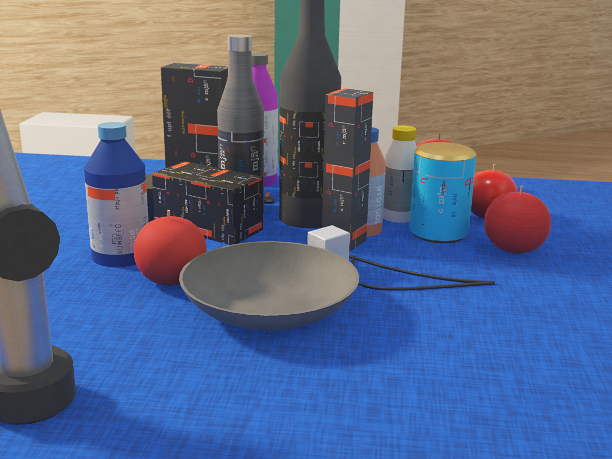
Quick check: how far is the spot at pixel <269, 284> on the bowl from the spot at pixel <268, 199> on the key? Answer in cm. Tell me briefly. Straight line: 28.6cm.
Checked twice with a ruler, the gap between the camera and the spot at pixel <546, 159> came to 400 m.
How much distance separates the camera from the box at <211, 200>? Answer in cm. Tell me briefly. I'd estimate 93.2cm.
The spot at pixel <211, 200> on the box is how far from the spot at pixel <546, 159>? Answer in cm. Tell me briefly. approx 334.5cm
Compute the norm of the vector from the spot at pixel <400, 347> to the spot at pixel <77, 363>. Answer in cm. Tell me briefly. Approximately 28.7cm.
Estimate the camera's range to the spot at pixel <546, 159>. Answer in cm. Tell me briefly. It looks closer to 398cm, so I'd double-check that 400 m.
